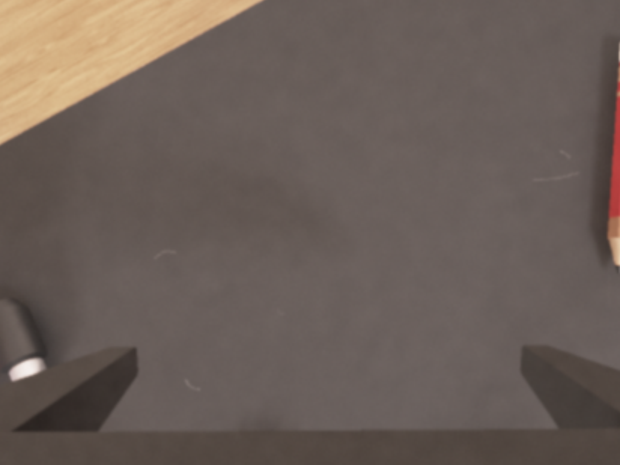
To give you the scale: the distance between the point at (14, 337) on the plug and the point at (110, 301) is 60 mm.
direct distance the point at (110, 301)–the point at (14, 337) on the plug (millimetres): 60
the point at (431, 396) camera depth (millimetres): 267
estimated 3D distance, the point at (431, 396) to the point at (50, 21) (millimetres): 2070
